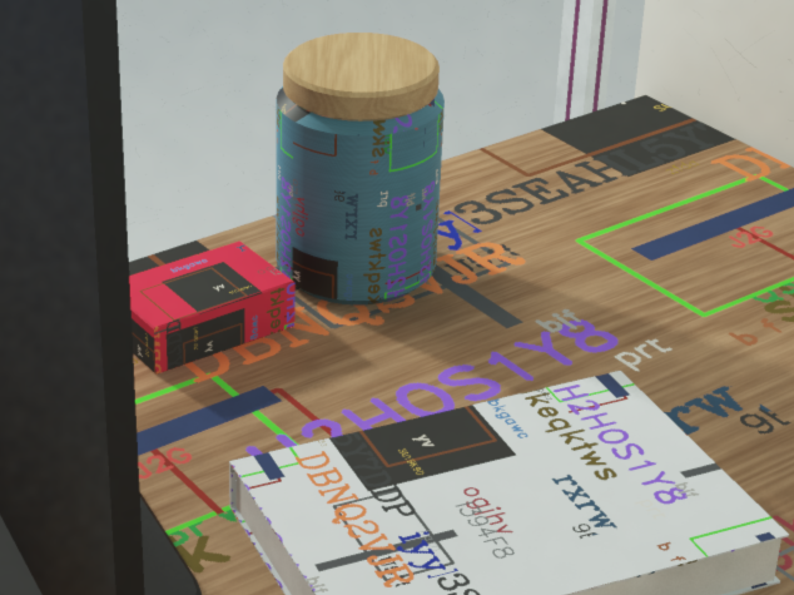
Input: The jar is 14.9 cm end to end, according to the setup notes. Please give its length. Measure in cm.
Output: 14.9
